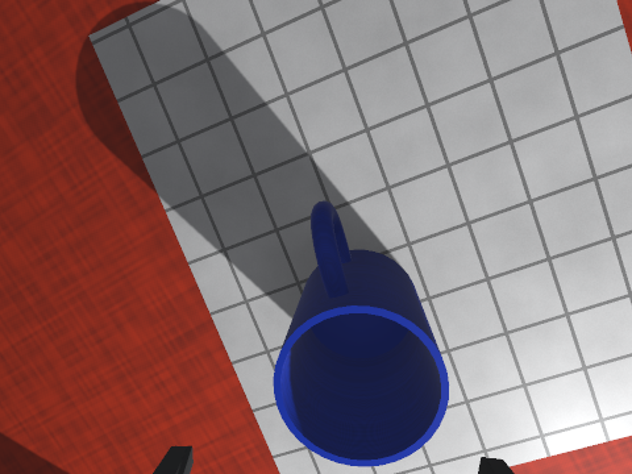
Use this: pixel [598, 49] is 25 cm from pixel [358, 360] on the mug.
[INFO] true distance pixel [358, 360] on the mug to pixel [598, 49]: 25 cm.
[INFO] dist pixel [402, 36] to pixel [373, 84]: 3.4 cm.
